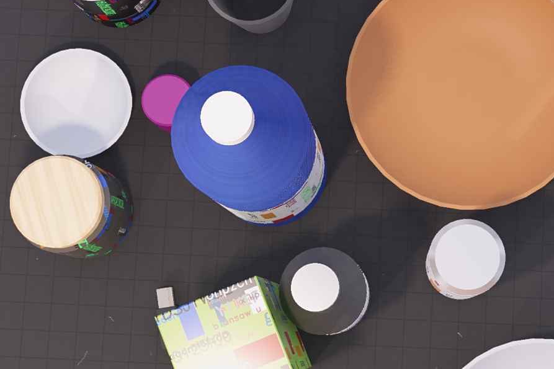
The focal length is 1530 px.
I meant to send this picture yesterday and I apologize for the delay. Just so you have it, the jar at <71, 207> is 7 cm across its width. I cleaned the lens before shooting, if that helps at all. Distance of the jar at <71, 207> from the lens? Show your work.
Actual size = 7.0 cm (given)
Endpoints: (57, 253), (85, 160)
Size in pixels = √((85 - 57)² + (253 - 160)²) = 97 px
Distance = focal length × actual size / size in pixels = 1530 × 7.0 / 97 = 110.4 cm
